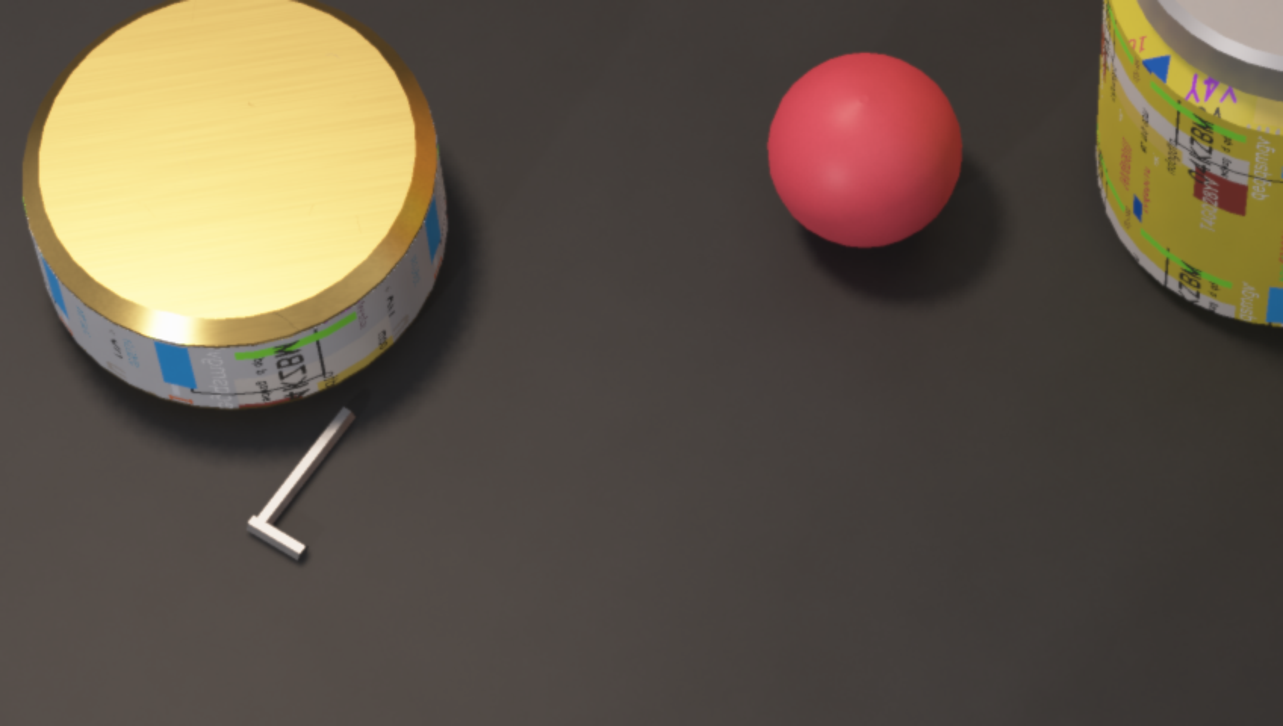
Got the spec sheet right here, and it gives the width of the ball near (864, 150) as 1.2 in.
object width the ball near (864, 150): 1.2 in
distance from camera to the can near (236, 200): 33.8 in
